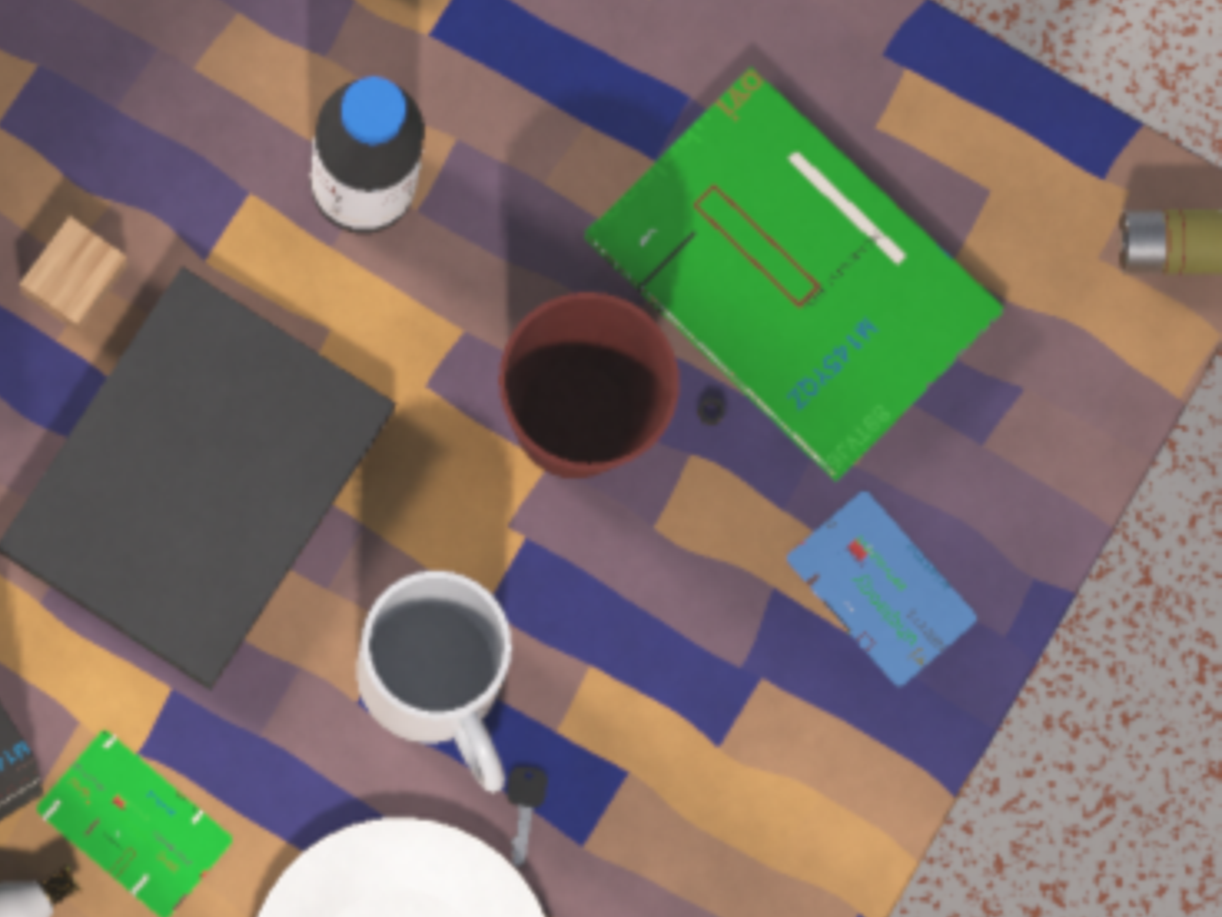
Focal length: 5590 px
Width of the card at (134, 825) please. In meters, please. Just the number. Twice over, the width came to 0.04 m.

0.04

